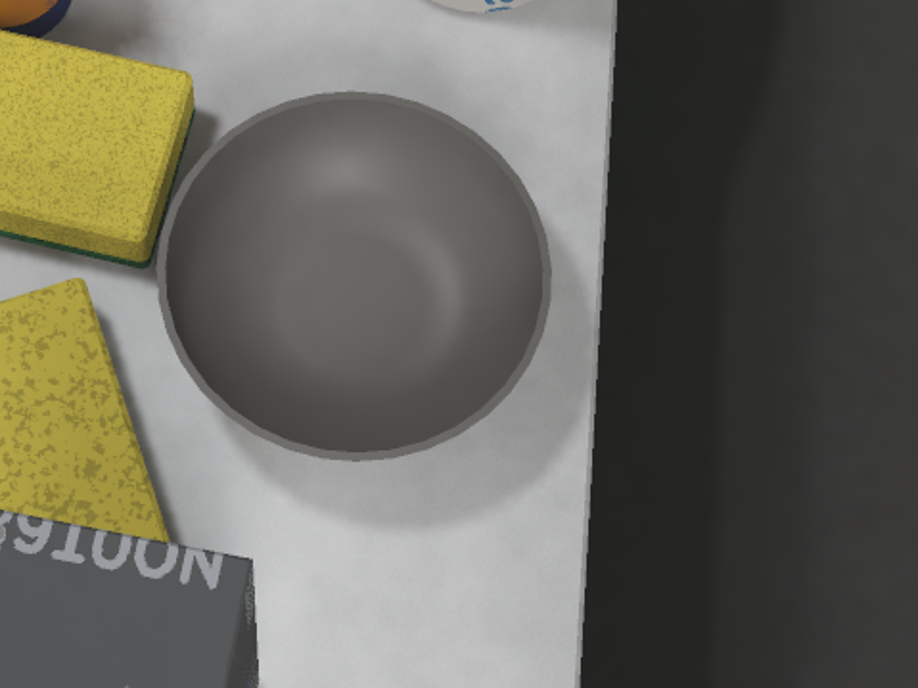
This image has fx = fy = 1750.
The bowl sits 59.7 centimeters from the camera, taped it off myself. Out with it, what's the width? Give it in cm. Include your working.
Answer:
Distance from the camera = 59.7 cm (your figure)
Endpoints: (158, 276), (550, 276)
Size in the image = 550 - 158 = 392 px
Real size = distance from the camera * size in the image / focal length = 59.7 * 392 / 1750 = 13.4 cm
